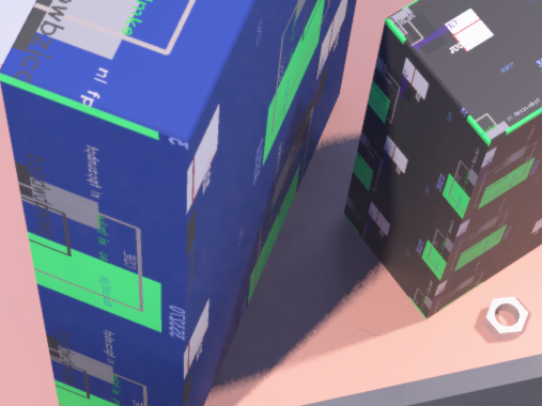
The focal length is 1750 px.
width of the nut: 1.6 cm.
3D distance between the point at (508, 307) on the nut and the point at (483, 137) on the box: 16.7 cm.
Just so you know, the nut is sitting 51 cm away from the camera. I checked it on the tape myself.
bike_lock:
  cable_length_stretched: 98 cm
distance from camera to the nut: 51 cm.
